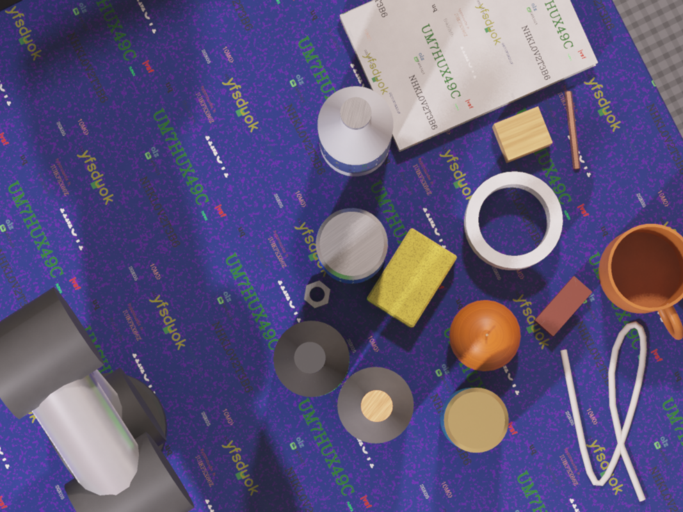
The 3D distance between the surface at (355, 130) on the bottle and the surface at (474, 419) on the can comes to 34 centimetres.
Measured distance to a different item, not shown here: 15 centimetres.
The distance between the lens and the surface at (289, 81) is 291 centimetres.
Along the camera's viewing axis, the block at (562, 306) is 287 centimetres out.
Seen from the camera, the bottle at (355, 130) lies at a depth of 263 centimetres.
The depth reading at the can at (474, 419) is 277 centimetres.
